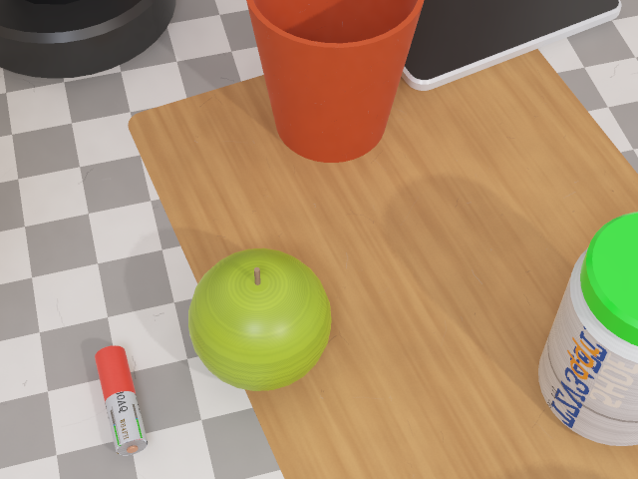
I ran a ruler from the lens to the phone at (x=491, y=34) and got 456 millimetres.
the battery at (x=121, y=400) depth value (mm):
345
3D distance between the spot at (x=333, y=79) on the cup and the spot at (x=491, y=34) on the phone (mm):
115
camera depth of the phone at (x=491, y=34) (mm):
456
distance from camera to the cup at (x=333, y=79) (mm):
371
